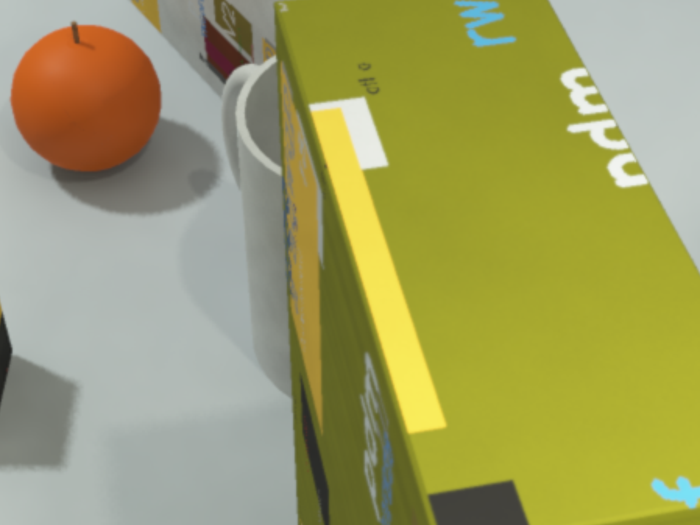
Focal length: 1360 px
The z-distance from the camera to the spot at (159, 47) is 68.5 cm.
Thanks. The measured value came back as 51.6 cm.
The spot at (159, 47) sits 51.6 cm from the camera.
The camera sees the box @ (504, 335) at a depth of 17.9 cm.
